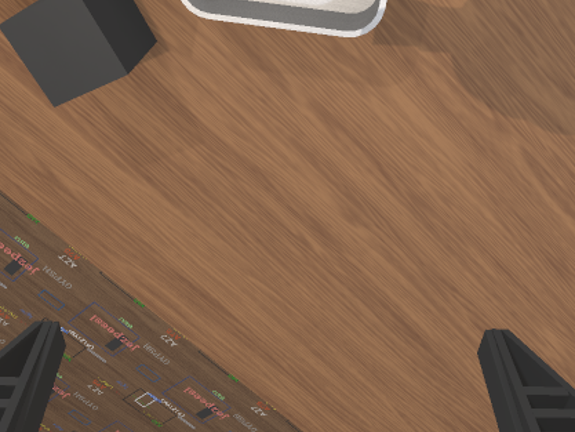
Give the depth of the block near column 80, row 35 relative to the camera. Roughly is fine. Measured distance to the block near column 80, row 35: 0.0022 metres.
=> It looks closer to 0.38 metres, so I'd double-check that 0.0022 metres.
